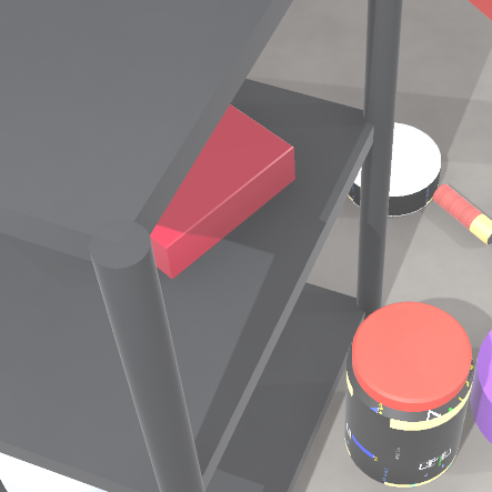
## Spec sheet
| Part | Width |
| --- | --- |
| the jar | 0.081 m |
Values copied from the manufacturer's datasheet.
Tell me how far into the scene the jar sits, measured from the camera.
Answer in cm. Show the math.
Actual span ≈ 8.1 cm (as stated)
Endpoints: (345, 391), (468, 397)
Apparent span = sqrt((468 - 345)^2 + (397 - 391)^2) = 123 px
Focal length ≈ 1070 px
Distance = focal length * actual span / apparent span = 1070 * 8.1 / 123 = 70.5 cm
